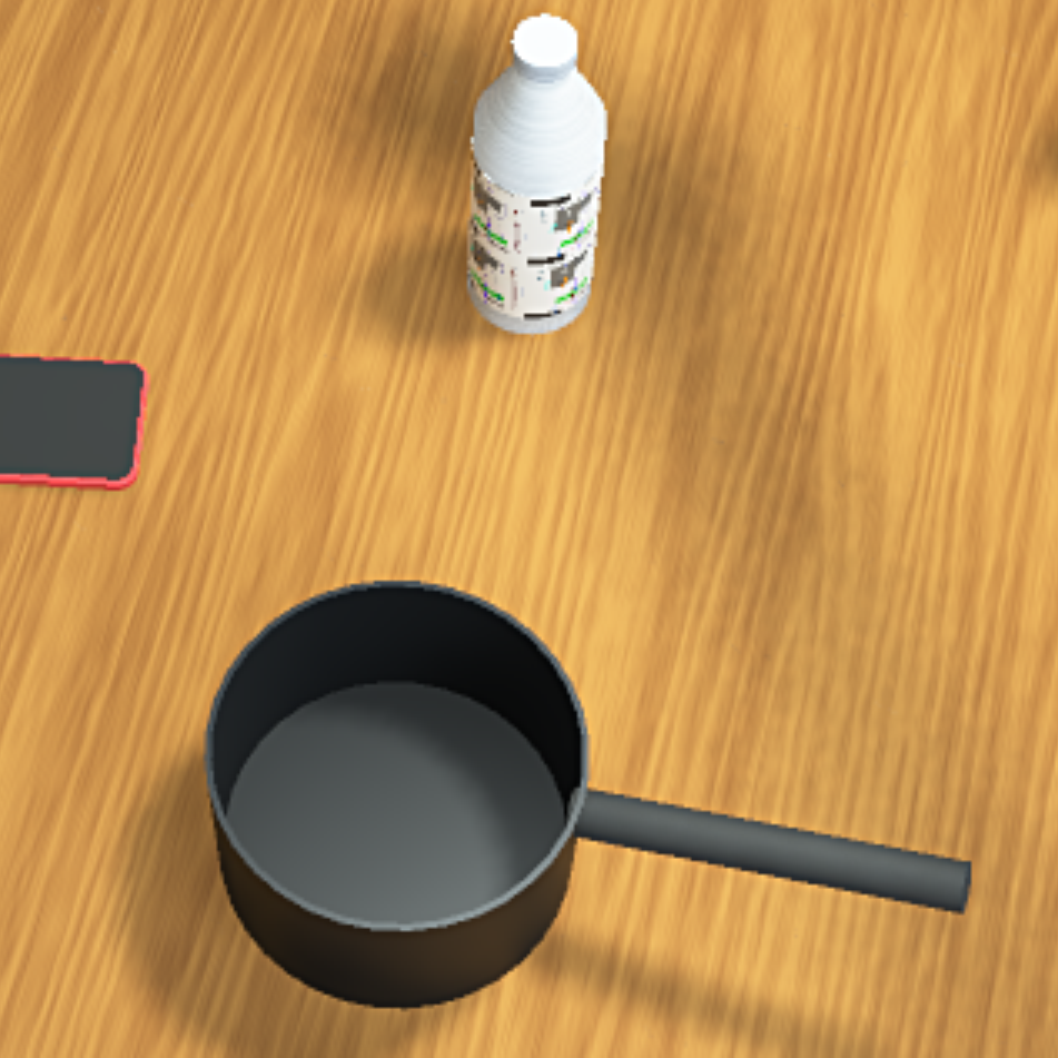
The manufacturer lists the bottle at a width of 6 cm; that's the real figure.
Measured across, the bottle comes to 6 cm.
